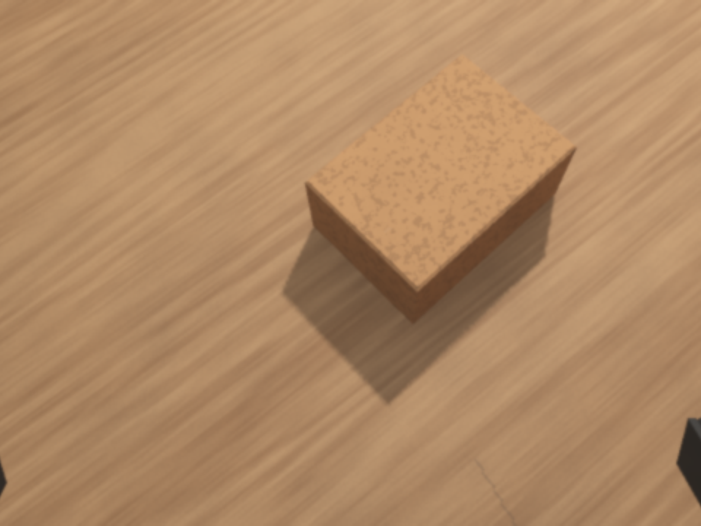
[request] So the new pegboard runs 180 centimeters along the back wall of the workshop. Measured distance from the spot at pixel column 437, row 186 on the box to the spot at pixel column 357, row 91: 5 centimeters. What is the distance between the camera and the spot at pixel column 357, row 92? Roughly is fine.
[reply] About 20 centimeters.
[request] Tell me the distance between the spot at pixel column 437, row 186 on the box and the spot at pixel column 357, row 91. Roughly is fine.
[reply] 5 centimeters.
